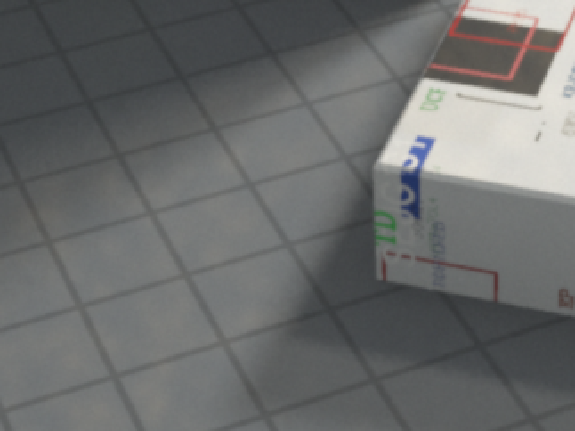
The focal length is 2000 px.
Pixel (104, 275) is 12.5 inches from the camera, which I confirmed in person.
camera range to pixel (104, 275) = 12.5 inches
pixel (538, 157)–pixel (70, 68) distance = 4 inches
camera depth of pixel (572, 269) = 11.7 inches
